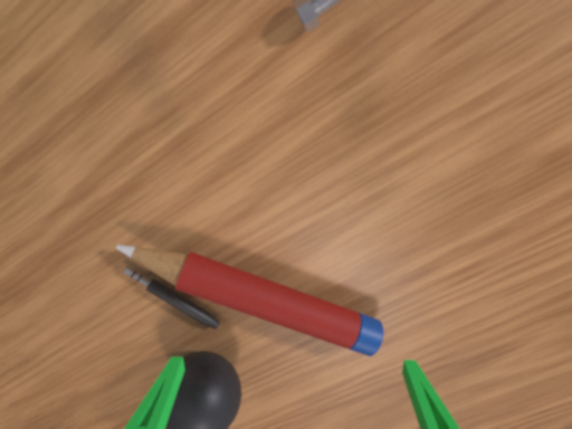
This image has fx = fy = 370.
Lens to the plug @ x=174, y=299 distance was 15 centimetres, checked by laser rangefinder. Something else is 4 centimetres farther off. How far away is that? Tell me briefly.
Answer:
That would be 19 centimetres.
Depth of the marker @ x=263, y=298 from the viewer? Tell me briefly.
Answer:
13.7 centimetres from the camera.
